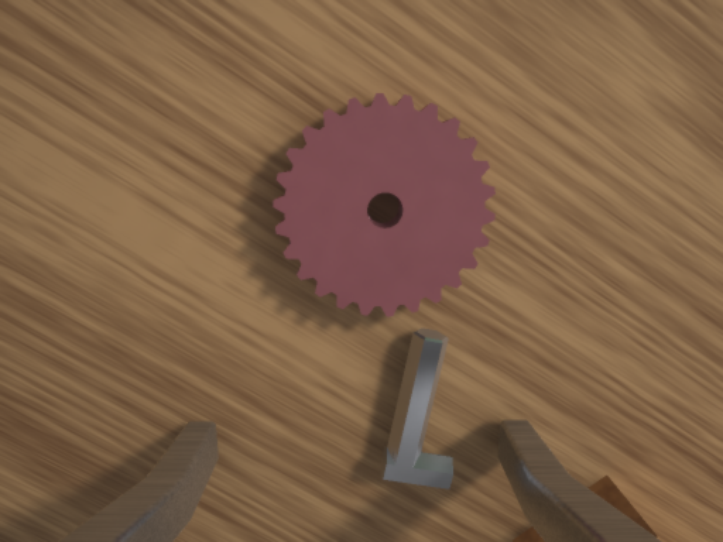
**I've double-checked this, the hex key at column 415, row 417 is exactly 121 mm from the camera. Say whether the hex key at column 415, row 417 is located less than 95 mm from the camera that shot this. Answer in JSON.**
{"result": false}

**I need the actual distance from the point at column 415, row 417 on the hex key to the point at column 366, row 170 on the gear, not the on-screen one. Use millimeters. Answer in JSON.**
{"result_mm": 61}

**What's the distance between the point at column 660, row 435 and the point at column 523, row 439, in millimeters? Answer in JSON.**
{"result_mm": 45}

